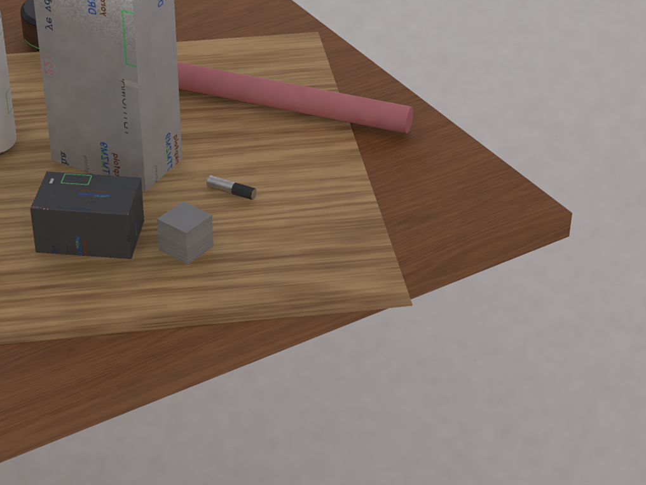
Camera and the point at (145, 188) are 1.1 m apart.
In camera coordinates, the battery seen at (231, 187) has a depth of 1.1 m.
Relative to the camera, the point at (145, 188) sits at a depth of 1.1 m.
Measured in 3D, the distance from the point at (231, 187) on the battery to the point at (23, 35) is 0.3 m.
